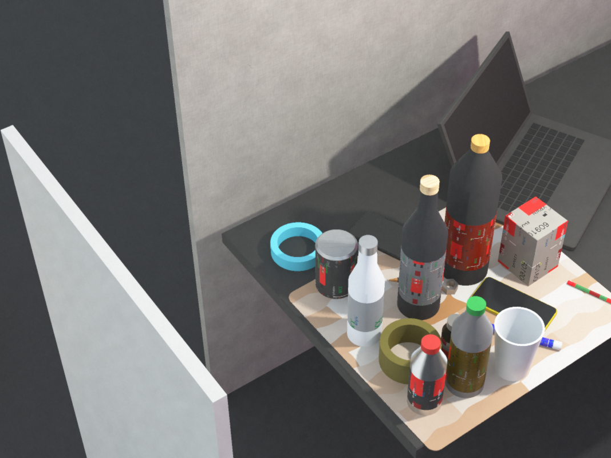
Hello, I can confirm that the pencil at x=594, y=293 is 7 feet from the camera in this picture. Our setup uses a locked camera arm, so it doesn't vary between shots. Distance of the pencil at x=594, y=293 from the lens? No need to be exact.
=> 7 feet
